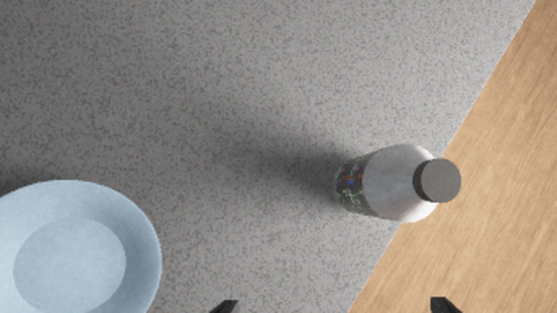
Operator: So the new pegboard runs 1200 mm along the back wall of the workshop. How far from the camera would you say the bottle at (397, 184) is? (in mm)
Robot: 257
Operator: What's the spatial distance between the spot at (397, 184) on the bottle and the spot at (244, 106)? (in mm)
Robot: 203
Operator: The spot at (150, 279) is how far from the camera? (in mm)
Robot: 365
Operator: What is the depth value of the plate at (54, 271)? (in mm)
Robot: 374
